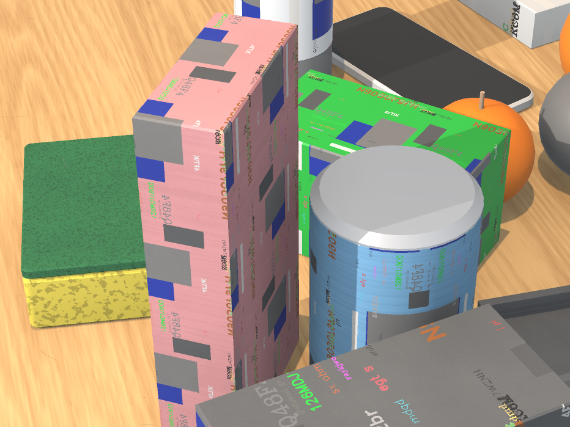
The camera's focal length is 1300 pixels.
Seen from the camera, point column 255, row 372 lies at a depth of 57.5 cm.
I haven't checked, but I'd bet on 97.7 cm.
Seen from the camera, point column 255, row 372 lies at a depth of 57.5 cm.
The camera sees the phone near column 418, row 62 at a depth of 84.3 cm.
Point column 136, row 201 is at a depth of 67.2 cm.
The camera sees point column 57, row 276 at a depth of 63.3 cm.
